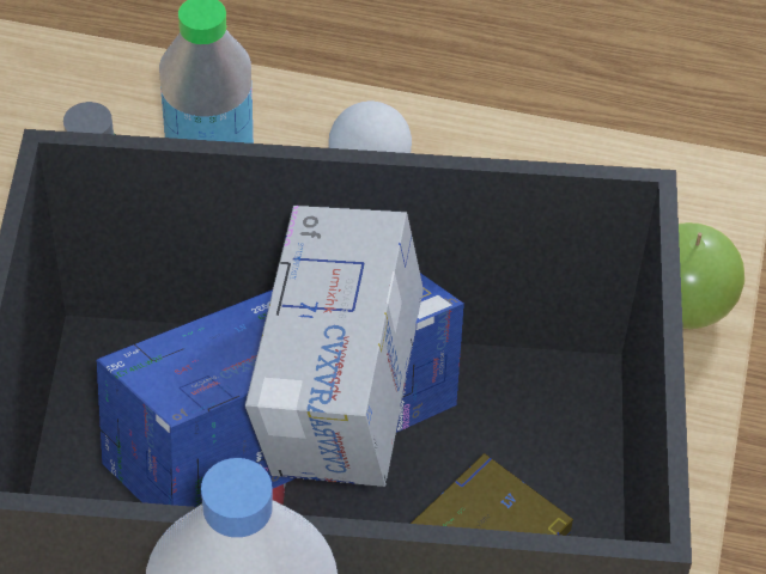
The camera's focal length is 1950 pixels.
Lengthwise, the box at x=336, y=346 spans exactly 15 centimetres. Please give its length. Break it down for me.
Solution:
Actual size = 15.0 cm (from the question)
There's nothing to calculate: the length is 15.0 cm.
